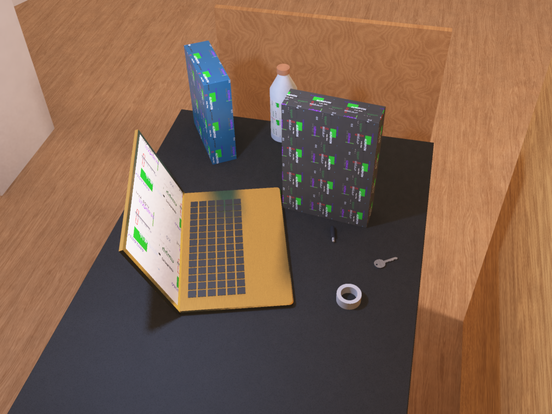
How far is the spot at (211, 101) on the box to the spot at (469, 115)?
6 feet
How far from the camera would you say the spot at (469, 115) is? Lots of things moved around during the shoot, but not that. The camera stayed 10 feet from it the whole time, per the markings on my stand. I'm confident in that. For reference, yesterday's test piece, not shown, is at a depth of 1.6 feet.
10 feet
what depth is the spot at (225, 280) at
4 feet
